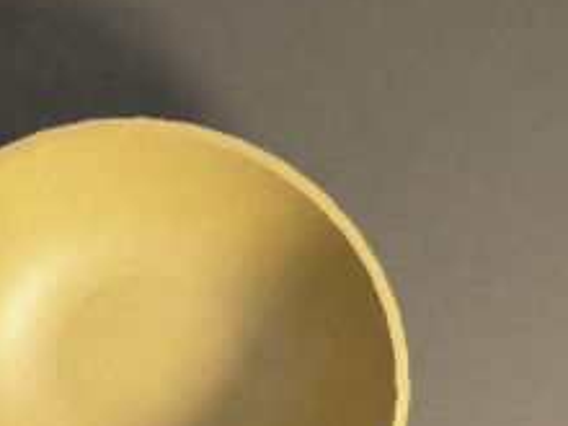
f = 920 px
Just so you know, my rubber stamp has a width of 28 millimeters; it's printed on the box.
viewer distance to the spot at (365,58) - 266 millimeters
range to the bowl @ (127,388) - 258 millimeters
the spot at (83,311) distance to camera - 256 millimeters
